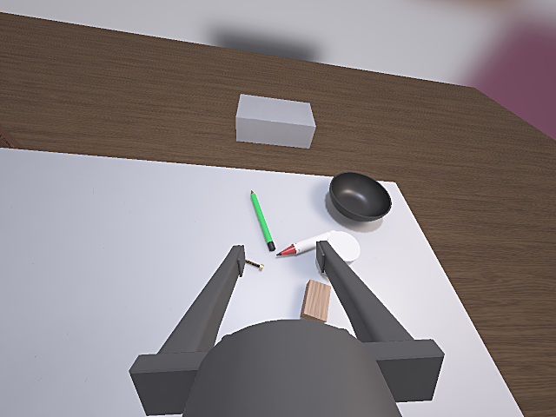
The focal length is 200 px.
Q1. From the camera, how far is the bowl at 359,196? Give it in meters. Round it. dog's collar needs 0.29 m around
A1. Its depth is about 0.46 m.

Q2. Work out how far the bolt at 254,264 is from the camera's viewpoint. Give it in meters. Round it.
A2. Maybe 0.32 m.

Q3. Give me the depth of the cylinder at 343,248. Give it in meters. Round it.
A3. The cylinder at 343,248 sits about 0.3 m away.

